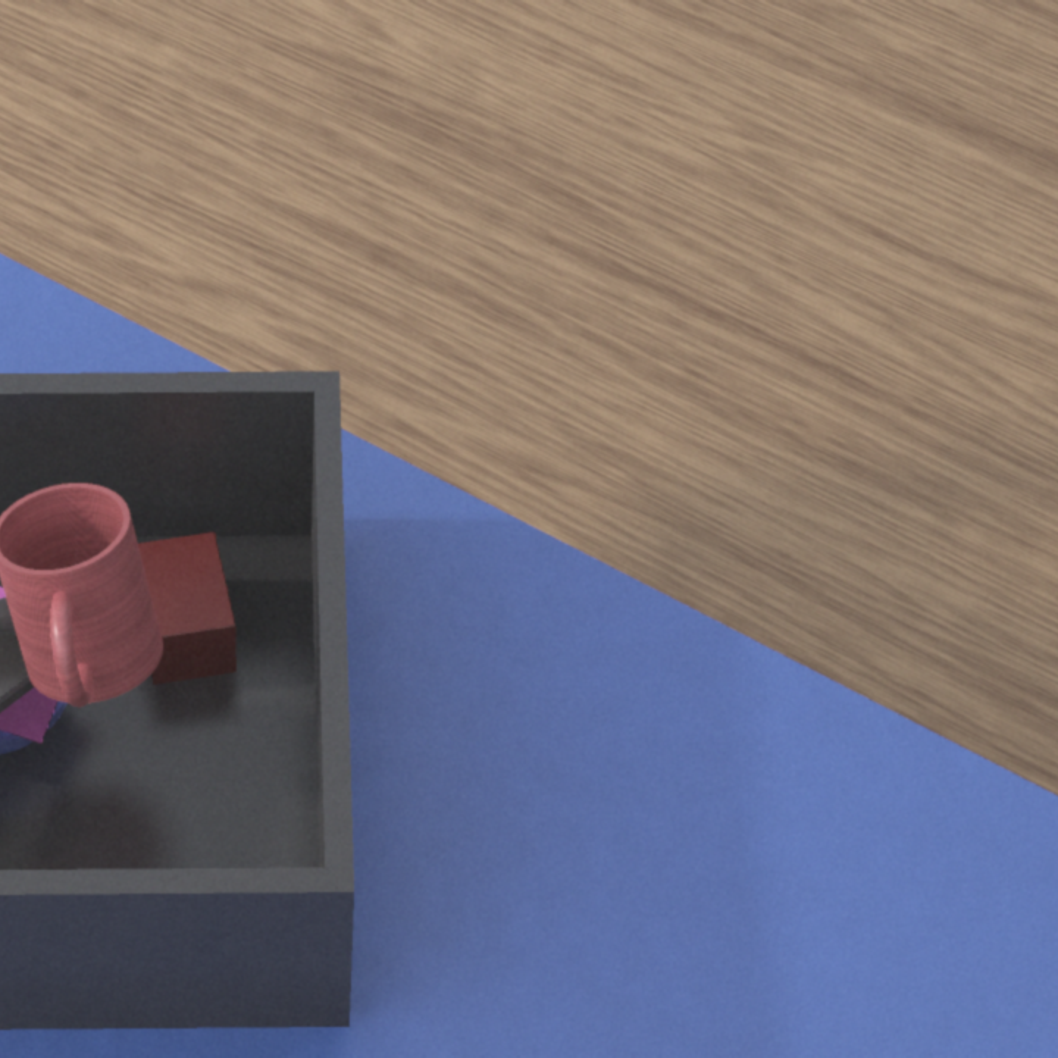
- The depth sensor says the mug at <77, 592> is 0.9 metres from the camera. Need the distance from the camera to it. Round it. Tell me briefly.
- That's given as 0.9 metres.
